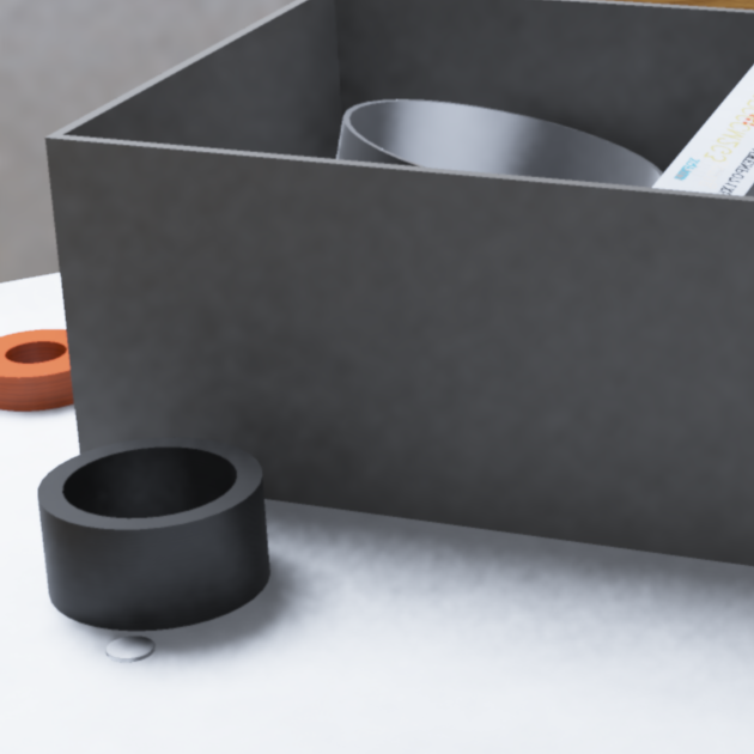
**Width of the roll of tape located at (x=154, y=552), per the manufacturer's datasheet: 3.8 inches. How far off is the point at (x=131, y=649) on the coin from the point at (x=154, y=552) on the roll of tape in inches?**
approximately 1.7 inches

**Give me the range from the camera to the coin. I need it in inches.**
approximately 45.8 inches

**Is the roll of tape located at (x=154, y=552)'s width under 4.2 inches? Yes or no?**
yes

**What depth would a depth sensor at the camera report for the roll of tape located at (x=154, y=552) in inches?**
approximately 46.1 inches

